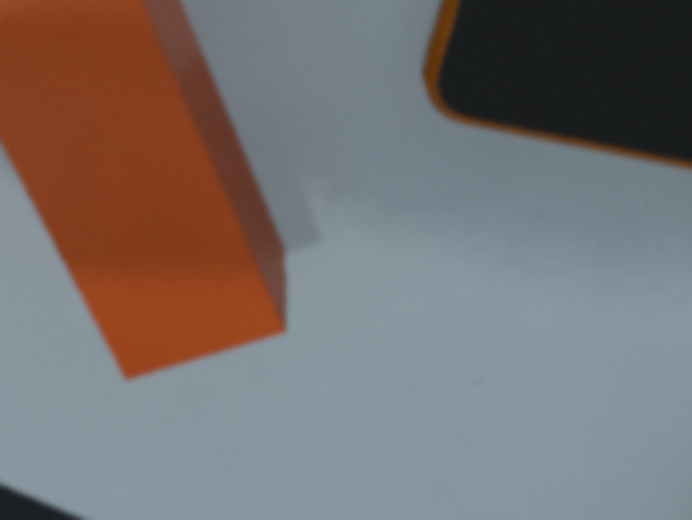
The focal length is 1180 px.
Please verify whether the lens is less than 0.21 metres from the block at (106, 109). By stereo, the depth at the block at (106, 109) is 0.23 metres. Nope.
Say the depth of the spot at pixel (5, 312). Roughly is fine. The camera is 0.3 metres from the spot at pixel (5, 312).
